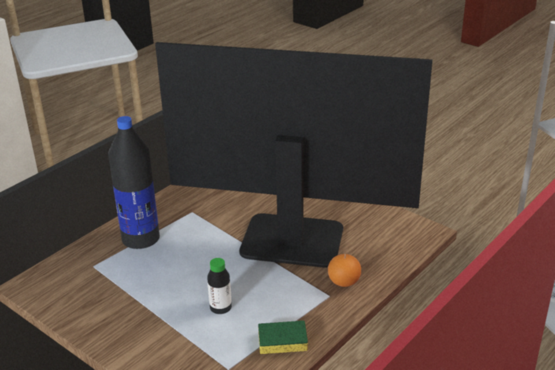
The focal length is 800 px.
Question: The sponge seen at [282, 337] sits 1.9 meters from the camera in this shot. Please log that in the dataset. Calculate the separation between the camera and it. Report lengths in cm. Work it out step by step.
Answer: Depth = 190.0 cm (your figure)
No estimate is needed, so the answer is 190.0 cm.
